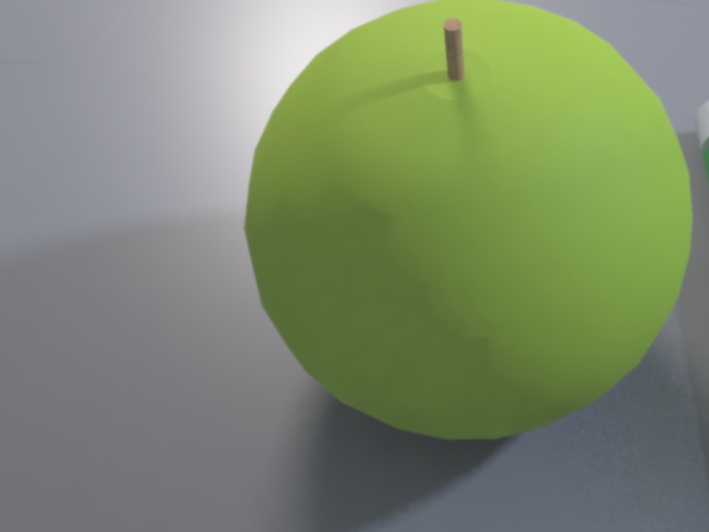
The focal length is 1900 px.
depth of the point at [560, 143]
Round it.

27 cm

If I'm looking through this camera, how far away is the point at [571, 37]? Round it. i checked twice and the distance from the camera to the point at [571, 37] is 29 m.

Roughly 29 cm. The 29 m figure must have the wrong number or unit.

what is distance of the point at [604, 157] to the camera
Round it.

27 cm

